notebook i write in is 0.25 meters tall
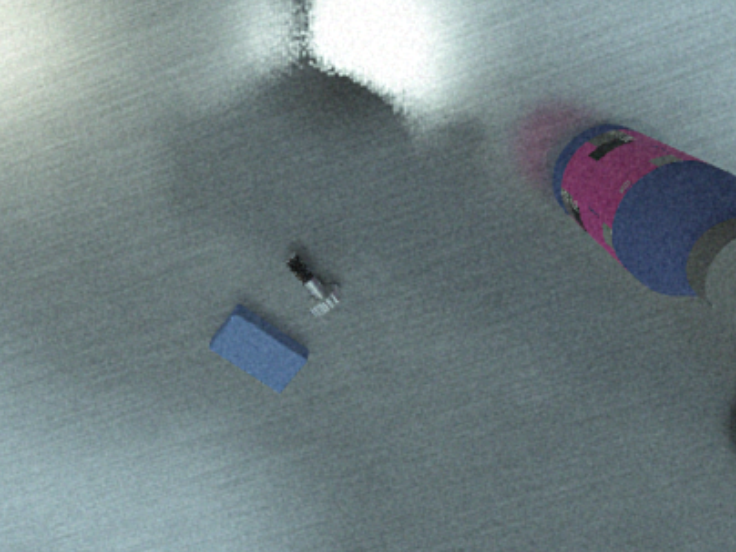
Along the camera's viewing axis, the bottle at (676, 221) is 0.24 meters out.
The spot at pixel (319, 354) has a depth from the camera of 0.37 meters.
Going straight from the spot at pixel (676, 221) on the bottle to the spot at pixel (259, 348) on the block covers 0.21 meters.
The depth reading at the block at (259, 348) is 0.36 meters.
